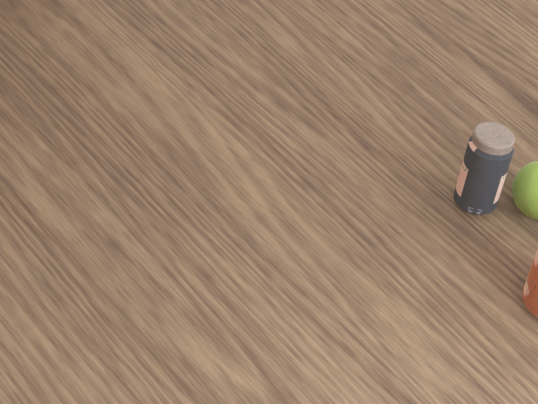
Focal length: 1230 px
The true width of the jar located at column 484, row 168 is 6 cm.
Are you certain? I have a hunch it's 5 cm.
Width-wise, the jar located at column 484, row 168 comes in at 6 cm.
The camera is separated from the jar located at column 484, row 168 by 161 cm.
